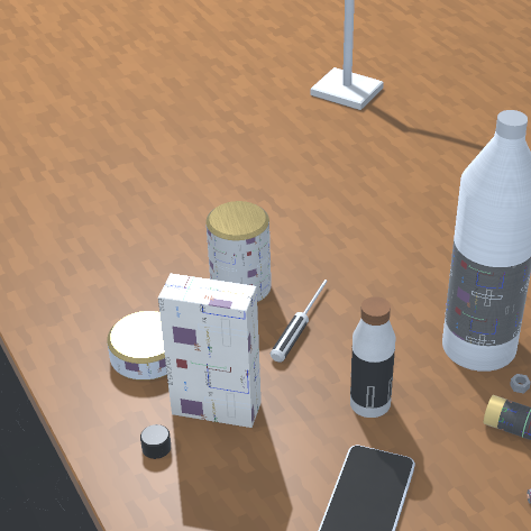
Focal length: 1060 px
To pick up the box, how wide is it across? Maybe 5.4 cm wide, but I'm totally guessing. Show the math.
Distance from the camera ≈ 108.5 cm
Endpoints: (165, 352), (258, 348)
Apparent size = √((258 − 165)² + (352 − 348)²) = 93 px
Actual size = distance from the camera × apparent size ÷ focal length = 108.5 × 93 ÷ 1060 = 9.5 cm
